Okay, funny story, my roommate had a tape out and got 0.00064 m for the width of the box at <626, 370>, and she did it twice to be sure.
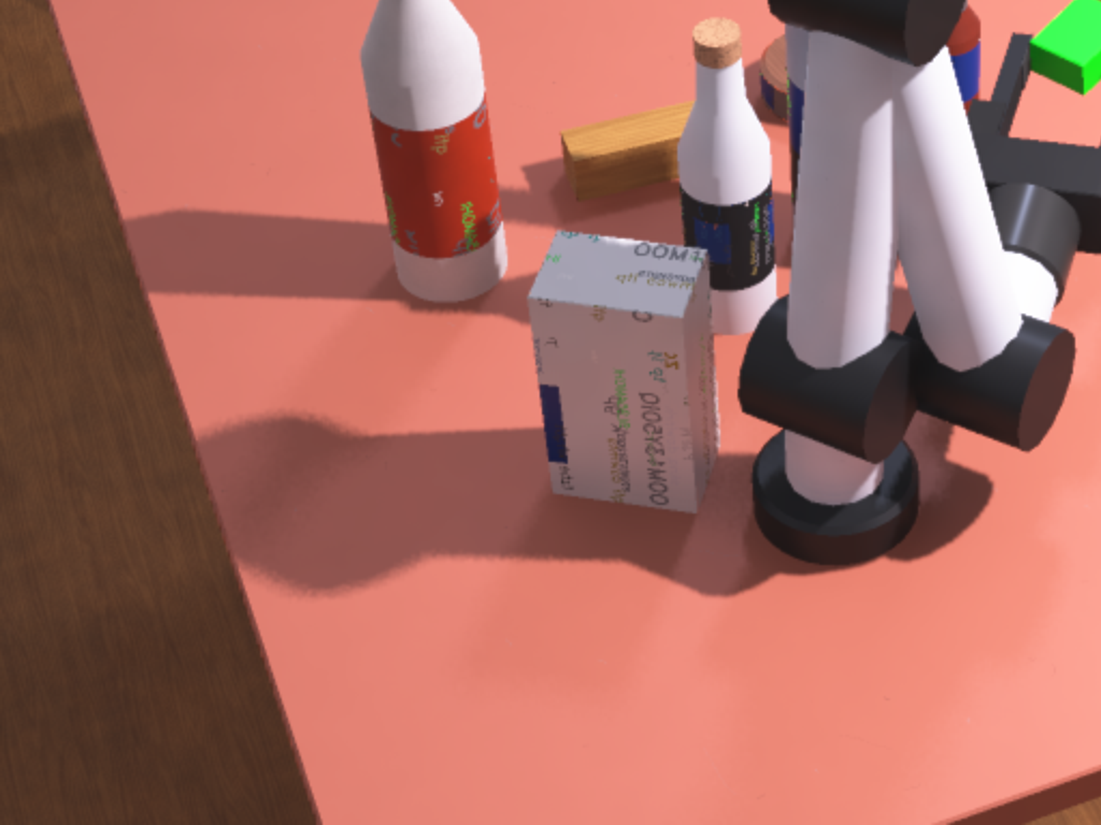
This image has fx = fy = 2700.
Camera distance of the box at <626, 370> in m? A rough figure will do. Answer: I'd say 1.6 m.
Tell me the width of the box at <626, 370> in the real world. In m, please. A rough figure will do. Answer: Roughly 0.1 m. The 0.00064 m figure must have the wrong number or unit.
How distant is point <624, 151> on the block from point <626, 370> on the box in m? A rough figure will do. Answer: Estimated: 0.3 m.
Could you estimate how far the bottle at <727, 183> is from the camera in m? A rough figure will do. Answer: I'd estimate 1.7 m.
